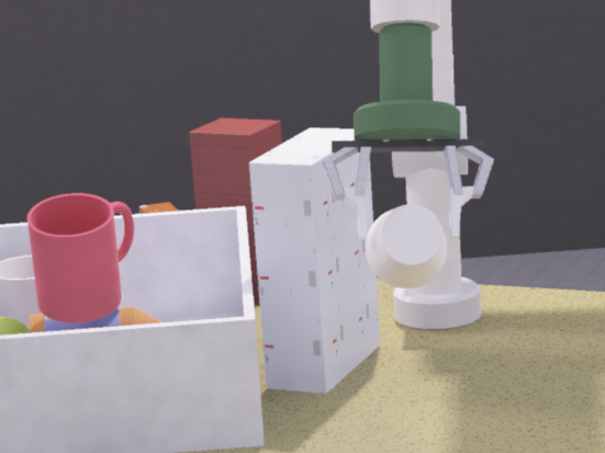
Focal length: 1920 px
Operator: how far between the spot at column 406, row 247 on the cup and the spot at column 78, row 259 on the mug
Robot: About 1.5 ft.
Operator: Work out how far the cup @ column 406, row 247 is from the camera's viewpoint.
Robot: About 4.7 ft.
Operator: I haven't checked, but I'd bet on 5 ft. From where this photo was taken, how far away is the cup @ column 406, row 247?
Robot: About 4.7 ft.
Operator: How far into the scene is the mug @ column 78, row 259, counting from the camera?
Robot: About 5.9 ft.
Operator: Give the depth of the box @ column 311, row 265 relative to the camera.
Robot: About 5.9 ft.
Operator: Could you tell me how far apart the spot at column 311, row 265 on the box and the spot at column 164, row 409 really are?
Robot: About 0.7 ft.
